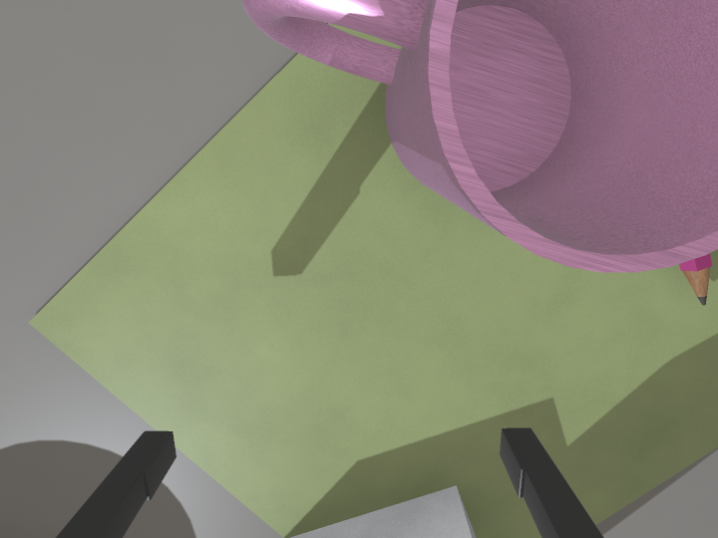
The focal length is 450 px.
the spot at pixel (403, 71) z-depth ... 9.7 centimetres.
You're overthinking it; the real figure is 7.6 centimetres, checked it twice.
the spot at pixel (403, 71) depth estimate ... 7.6 centimetres.
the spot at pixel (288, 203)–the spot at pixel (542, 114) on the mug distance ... 7.3 centimetres.
